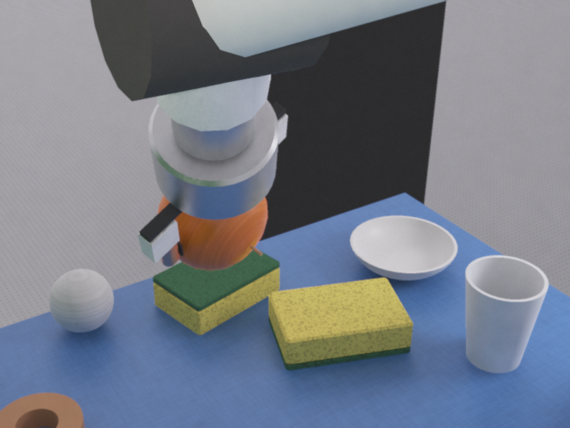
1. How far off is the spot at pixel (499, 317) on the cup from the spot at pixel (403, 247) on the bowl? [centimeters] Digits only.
21.3
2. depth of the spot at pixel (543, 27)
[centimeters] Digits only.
456.1
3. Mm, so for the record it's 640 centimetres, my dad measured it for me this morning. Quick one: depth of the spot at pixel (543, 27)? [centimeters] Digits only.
640
